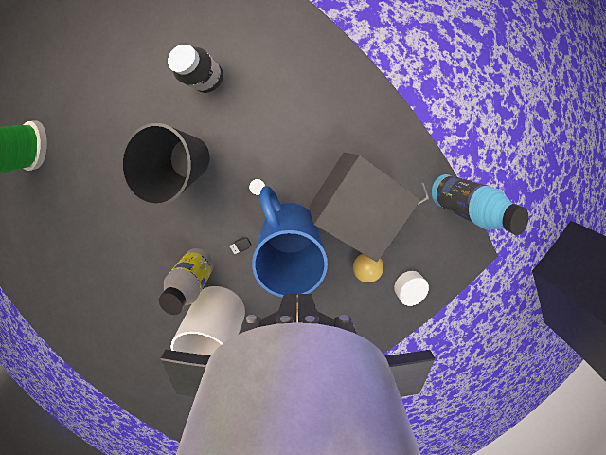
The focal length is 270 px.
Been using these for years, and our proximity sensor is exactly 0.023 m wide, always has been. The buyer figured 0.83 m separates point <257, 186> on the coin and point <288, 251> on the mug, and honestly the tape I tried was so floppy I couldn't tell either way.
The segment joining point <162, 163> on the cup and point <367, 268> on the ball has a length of 0.299 m.
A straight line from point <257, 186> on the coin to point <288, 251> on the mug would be 0.099 m long.
